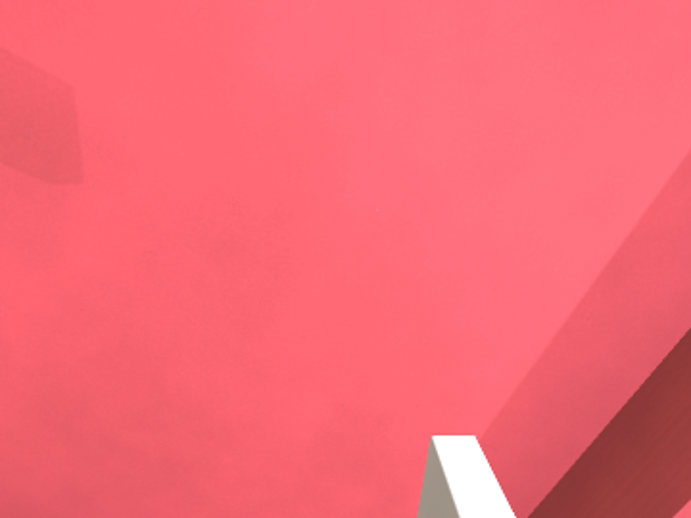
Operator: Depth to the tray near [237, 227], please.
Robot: 17.3 centimetres
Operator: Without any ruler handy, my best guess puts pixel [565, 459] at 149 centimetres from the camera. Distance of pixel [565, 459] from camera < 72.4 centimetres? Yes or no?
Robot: Yes
